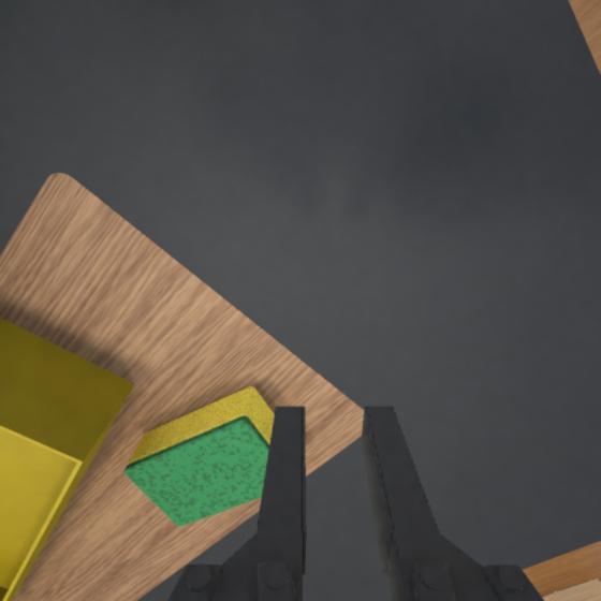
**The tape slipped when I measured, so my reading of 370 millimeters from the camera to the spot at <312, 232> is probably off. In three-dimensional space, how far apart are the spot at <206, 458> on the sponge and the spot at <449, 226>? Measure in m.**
roughly 0.215 metres

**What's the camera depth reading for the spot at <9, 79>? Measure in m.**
roughly 0.21 metres

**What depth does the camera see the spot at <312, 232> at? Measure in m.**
roughly 0.238 metres

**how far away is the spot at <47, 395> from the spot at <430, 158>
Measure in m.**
roughly 0.267 metres

